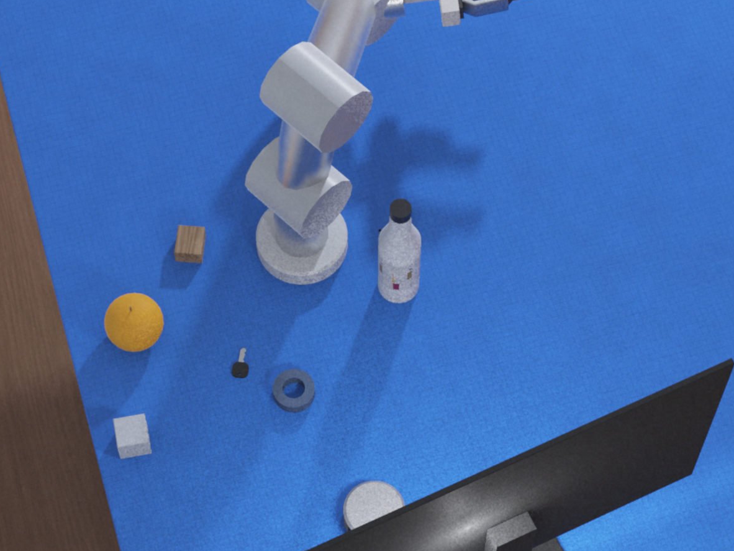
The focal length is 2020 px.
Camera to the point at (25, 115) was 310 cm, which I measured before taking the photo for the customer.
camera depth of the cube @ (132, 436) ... 281 cm
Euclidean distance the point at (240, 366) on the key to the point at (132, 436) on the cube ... 19 cm
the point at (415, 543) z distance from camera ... 242 cm
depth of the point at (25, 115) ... 310 cm
